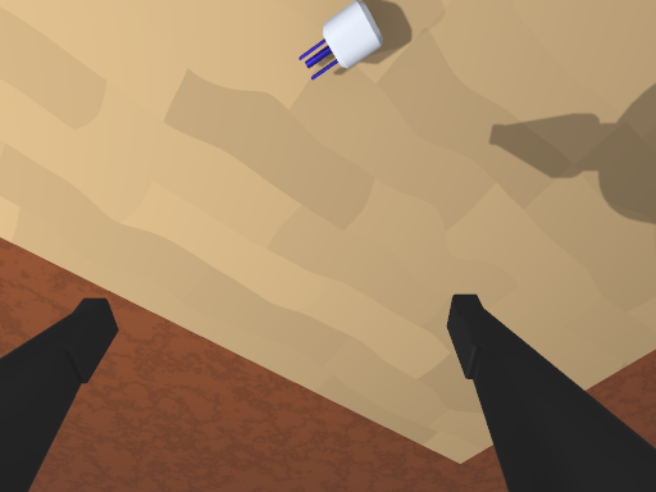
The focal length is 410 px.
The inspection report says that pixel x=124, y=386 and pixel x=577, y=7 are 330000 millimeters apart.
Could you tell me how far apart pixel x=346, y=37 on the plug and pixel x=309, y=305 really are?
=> approximately 222 millimeters
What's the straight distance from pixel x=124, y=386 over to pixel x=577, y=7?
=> About 2042 millimeters, going by the photo. Is 330000 millimeters a typo?
